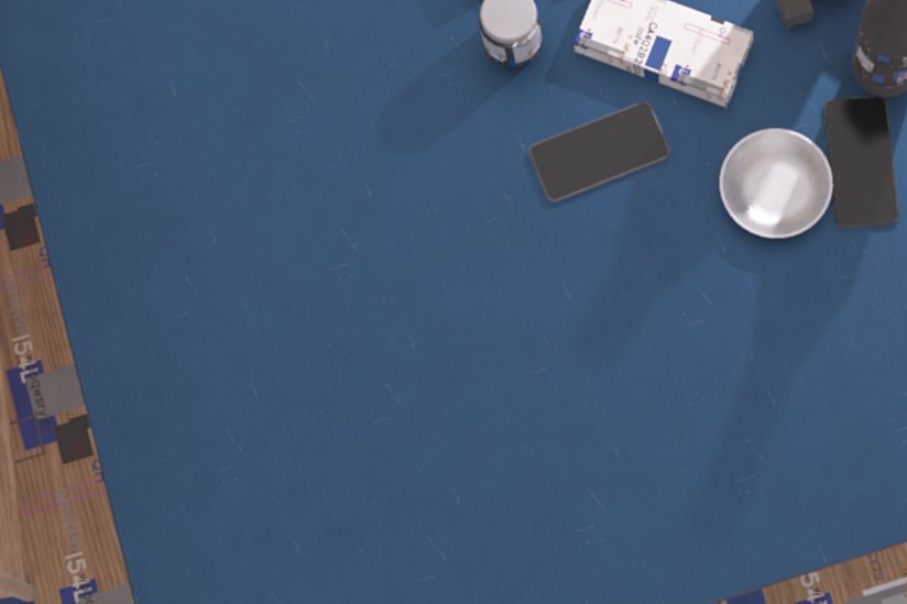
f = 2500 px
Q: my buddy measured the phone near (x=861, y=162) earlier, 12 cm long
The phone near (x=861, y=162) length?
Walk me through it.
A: Actual span = 12.0 cm (given)
There's nothing to calculate: the length is 12.0 cm.
